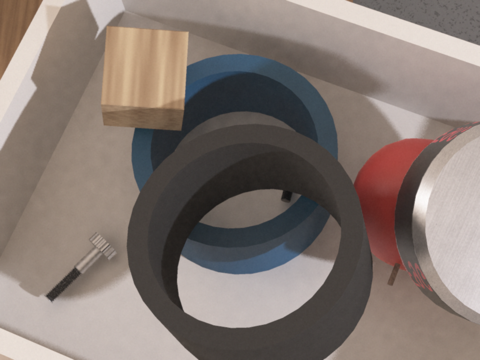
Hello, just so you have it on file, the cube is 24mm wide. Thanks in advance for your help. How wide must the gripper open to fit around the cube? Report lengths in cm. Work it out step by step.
True span = 2.4 cm (as stated)
There's nothing to calculate: the width is 2.4 cm.
